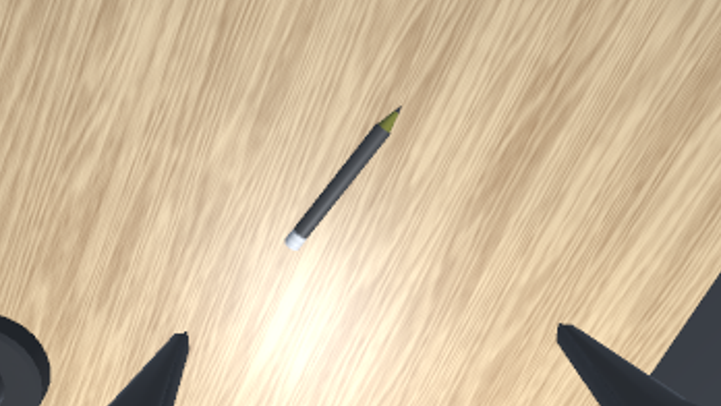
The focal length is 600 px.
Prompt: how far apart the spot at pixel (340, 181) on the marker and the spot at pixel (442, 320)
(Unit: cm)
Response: ~12.9 centimeters

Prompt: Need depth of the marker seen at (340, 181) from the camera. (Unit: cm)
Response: ~37.8 centimeters

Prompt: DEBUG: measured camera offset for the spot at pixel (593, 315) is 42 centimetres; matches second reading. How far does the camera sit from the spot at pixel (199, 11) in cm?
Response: ~32.2 centimeters

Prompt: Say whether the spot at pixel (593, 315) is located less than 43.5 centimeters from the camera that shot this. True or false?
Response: true

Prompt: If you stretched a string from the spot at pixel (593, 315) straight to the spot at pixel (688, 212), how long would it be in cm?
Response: ~8.7 centimeters

